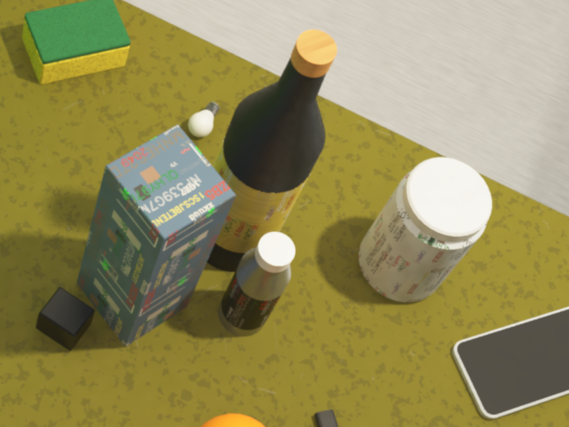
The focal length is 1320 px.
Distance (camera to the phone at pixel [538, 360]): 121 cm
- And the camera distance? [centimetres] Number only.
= 121
